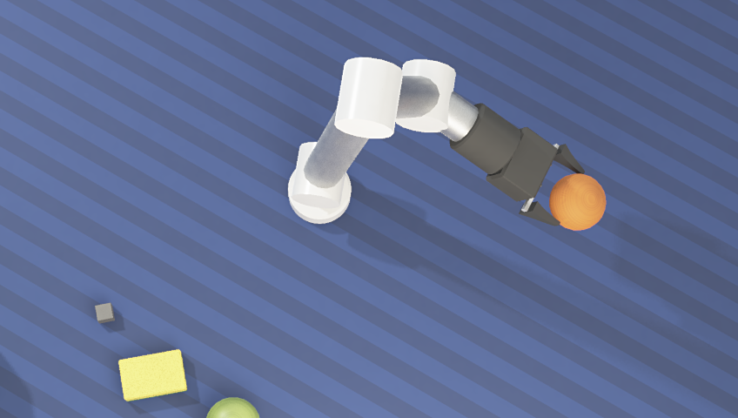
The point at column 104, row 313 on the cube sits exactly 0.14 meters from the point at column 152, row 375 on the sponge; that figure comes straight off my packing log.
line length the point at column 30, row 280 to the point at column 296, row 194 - 0.5 meters.
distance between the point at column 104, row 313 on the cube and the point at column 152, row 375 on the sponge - 0.14 meters.
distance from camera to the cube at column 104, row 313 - 2.7 meters.
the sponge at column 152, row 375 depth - 2.68 meters.
